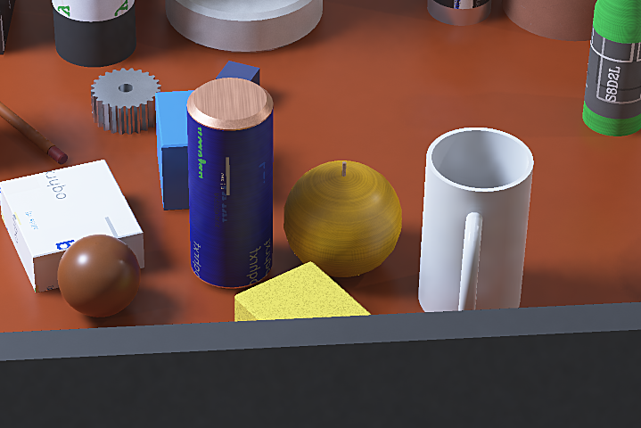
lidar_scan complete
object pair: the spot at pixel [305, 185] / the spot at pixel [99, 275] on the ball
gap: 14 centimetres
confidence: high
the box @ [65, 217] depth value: 136 centimetres
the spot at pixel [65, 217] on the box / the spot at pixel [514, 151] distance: 29 centimetres
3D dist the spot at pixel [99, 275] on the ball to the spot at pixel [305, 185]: 14 centimetres
